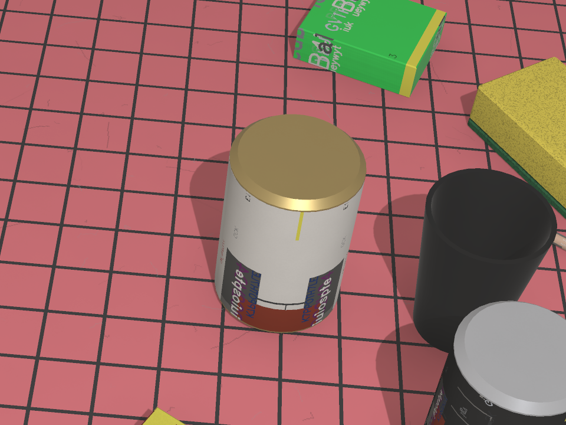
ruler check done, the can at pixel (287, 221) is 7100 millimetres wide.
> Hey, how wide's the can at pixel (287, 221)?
I think there's been a mix-up: it looks like 72 millimetres, not 7100 millimetres.
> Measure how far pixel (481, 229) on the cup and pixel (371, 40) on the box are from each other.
204 millimetres
